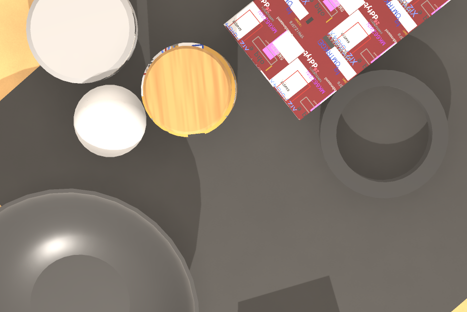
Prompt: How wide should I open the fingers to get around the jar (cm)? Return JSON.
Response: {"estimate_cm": 7}

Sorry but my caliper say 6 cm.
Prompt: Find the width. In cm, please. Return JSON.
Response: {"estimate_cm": 6}

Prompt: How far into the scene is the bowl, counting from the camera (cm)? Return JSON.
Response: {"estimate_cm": 96}

